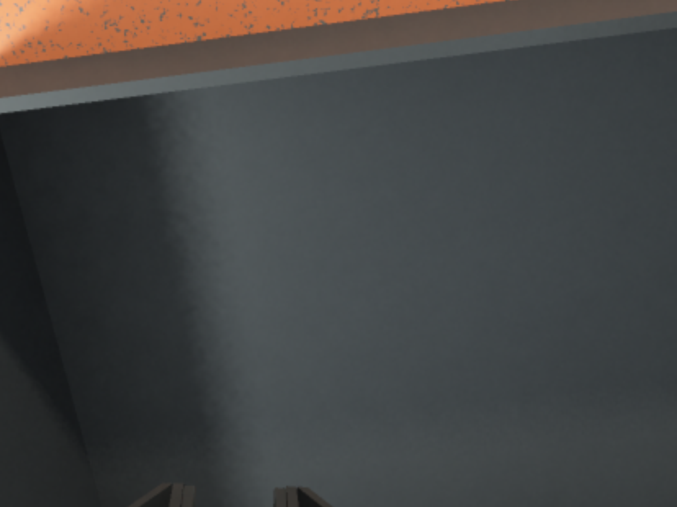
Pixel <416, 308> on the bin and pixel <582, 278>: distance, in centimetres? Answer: roughly 6.5 cm
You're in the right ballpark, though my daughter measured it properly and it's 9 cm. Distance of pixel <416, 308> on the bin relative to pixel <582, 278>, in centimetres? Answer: 9 cm
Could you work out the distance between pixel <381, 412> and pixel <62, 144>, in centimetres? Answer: roughly 23.5 cm
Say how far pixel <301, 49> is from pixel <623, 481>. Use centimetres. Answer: roughly 34.8 cm
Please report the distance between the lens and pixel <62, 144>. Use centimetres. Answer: roughly 32.3 cm
